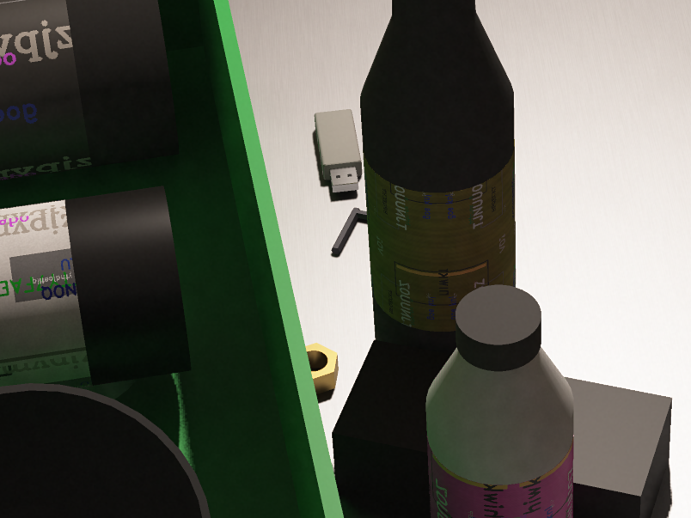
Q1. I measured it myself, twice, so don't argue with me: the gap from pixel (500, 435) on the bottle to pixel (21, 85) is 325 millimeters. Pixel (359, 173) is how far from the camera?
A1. Around 1135 millimeters

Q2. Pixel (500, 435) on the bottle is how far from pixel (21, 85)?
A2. 325 millimeters

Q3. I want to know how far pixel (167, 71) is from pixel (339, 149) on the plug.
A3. Around 95 millimeters

